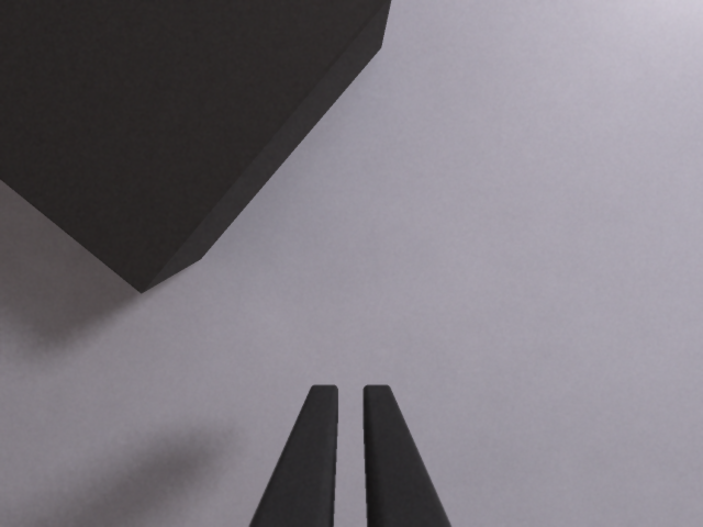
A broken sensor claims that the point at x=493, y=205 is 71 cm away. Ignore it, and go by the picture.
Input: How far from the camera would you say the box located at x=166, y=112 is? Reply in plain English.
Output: Estimated at 10.5 cm.
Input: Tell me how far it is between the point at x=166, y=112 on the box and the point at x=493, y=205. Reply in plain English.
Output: Looks like 10.5 cm.
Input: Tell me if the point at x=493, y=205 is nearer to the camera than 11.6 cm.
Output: No.
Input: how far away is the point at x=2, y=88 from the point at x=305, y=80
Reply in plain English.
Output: It's about 6.9 cm.
